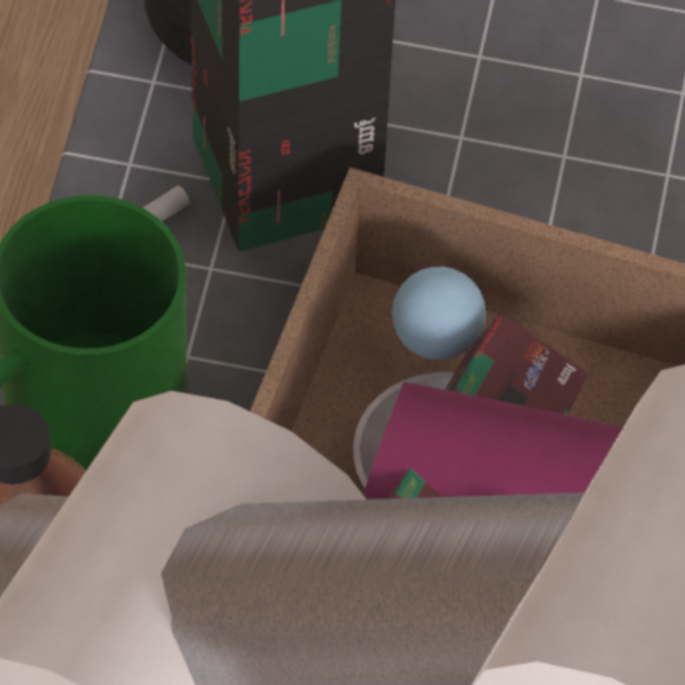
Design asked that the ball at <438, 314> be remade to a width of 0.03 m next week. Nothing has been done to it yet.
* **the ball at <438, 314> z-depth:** 1.62 m
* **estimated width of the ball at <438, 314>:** 0.04 m
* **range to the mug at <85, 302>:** 1.67 m
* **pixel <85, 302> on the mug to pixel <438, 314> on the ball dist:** 0.17 m
